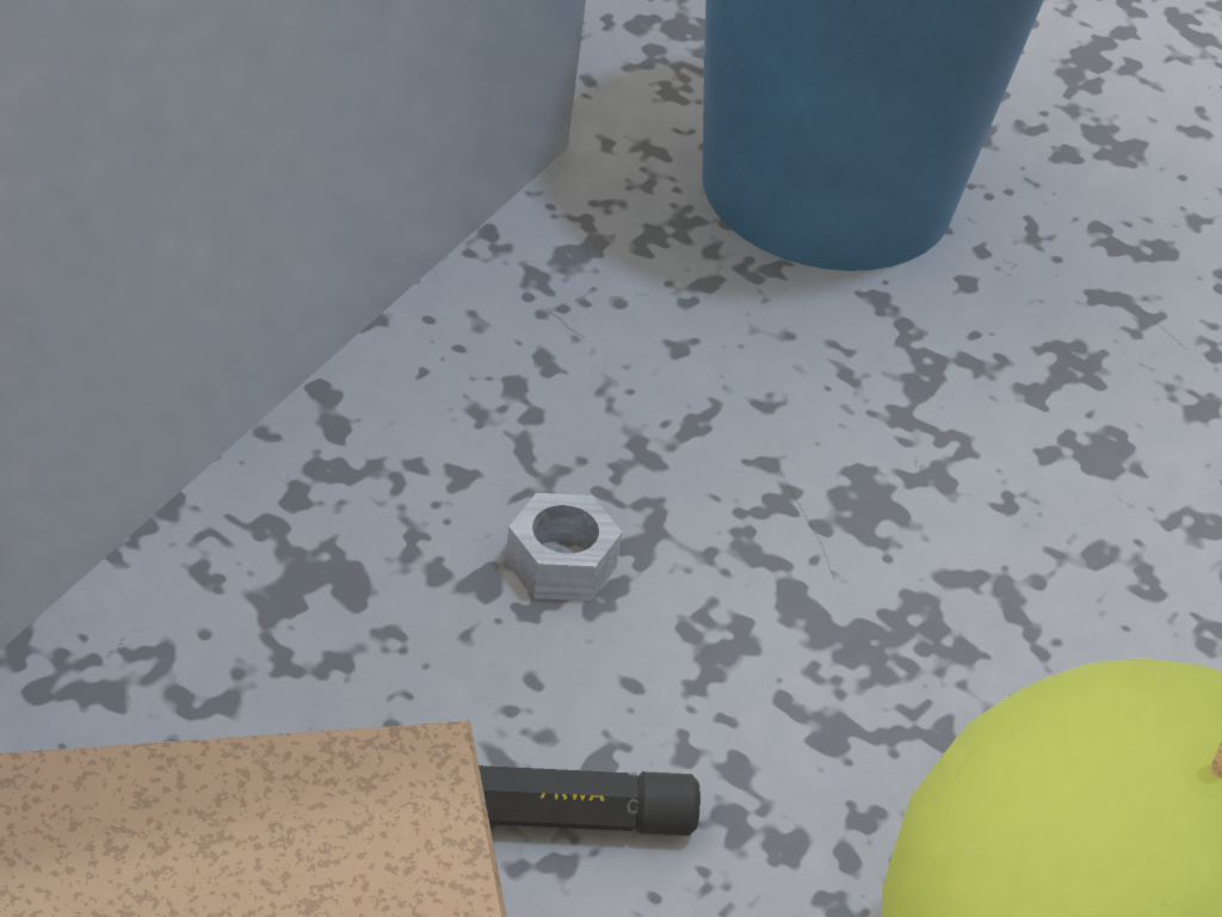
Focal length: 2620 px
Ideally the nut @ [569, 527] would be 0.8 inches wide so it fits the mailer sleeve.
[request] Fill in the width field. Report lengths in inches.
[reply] Looks like 0.7 inches.
